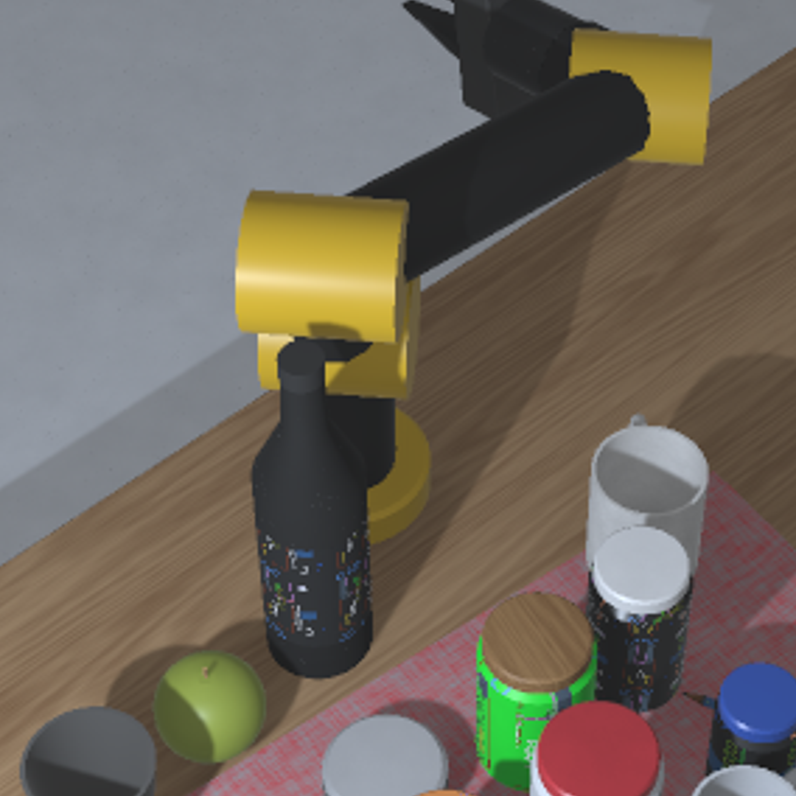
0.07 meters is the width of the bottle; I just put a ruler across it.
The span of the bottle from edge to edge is 0.07 meters.
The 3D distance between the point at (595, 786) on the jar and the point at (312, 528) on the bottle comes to 0.25 meters.
